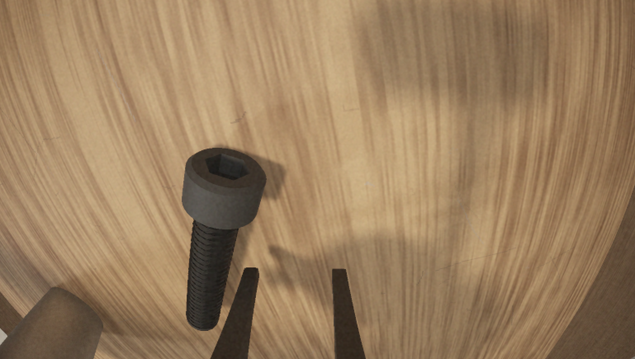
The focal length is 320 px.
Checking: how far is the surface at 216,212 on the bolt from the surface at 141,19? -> About 8.1 cm apart.
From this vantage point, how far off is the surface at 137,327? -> Estimated at 20.4 cm.
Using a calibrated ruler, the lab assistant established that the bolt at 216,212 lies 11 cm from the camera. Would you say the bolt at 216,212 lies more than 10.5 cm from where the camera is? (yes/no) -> Yes
